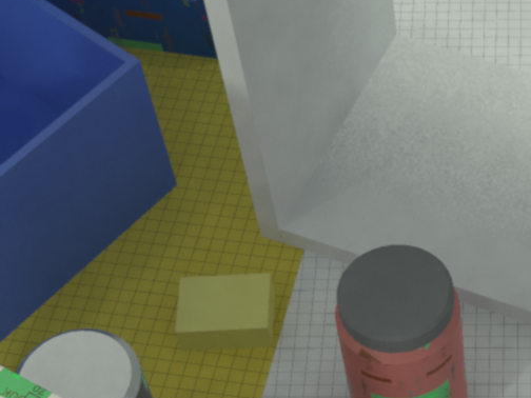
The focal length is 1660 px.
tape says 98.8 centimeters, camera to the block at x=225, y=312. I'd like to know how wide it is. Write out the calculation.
Distance from the camera ~ 98.8 cm, as given
Endpoints: (177, 314), (273, 309)
Apparent span = sqrt((273 - 177)**2 + (314 - 309)**2) = 96 px
True span = distance from the camera * apparent span / focal length = 98.8 * 96 / 1660 = 5.7 cm
